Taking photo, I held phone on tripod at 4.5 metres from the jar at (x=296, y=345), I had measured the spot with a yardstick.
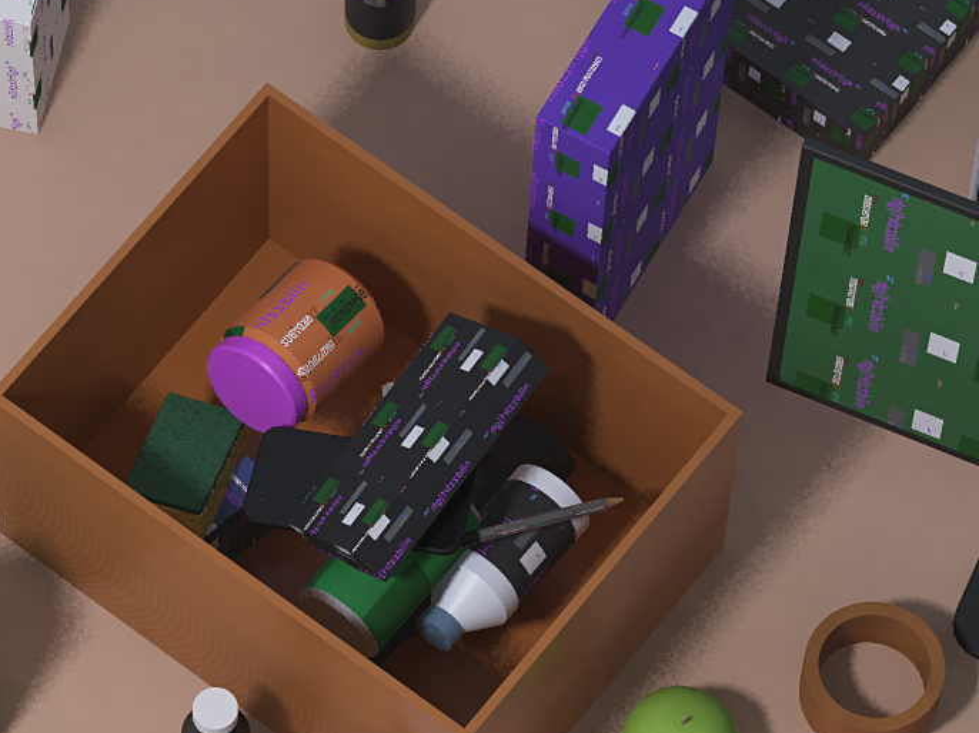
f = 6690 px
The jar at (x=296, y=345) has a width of 0.08 metres.
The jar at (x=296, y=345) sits 4.5 metres from the camera.
